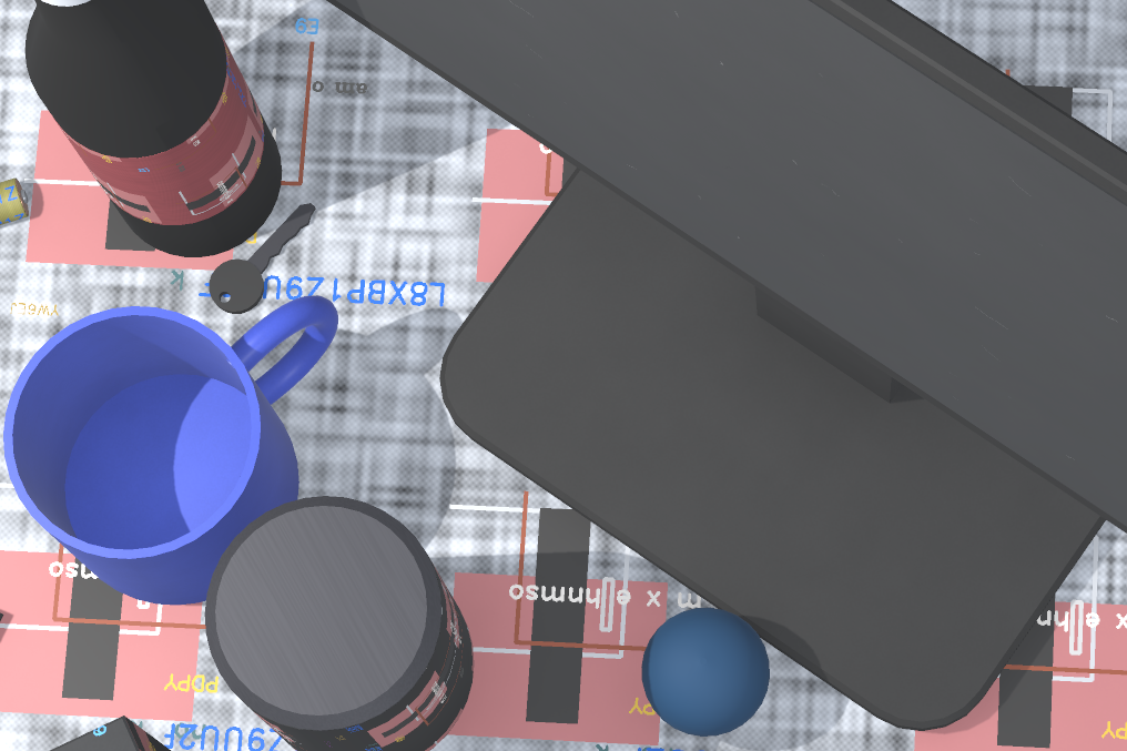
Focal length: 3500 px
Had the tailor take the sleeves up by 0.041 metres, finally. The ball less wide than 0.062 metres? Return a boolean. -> True
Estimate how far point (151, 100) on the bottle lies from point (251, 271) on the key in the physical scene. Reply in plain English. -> Straight line: 0.147 metres.
